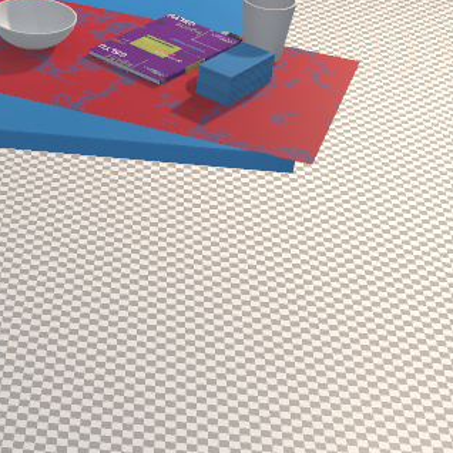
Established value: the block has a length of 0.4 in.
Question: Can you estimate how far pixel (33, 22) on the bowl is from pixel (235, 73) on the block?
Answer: Approximately 1.2 feet.

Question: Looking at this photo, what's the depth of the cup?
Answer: Approximately 7.3 feet.

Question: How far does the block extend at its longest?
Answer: 0.4 in can't be right. It looks like about 0.4 feet.

